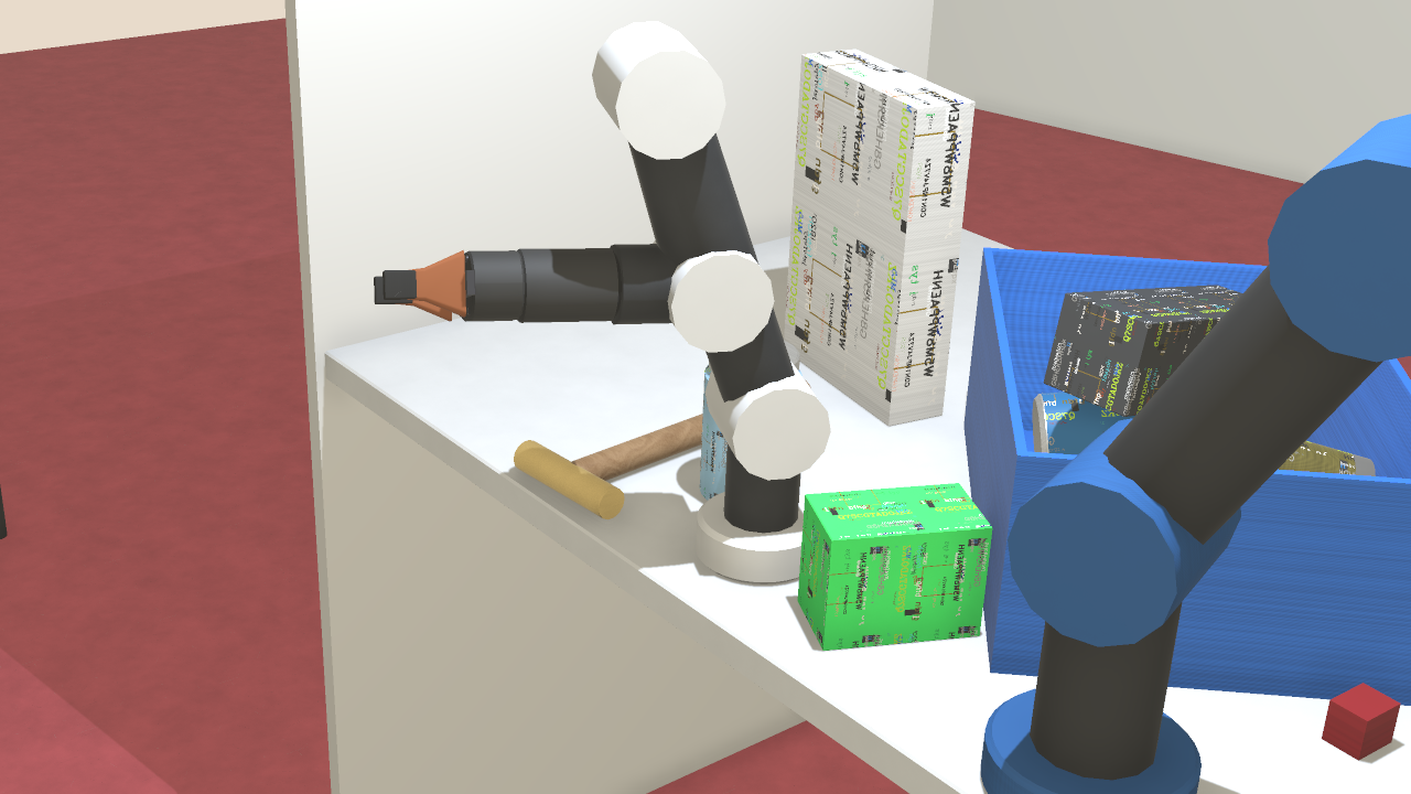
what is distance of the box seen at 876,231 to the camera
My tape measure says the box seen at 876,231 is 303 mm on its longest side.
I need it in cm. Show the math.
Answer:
Actual size = 30.3 cm (your figure)
Edge pixels: (855, 400), (890, 64)
Apparent size = √((890 − 855)² + (400 − 64)²) = 338 px
Focal length ≈ 1810 px
Distance = focal length × actual size ÷ apparent size = 1810 × 30.3 ÷ 338 = 162.3 cm
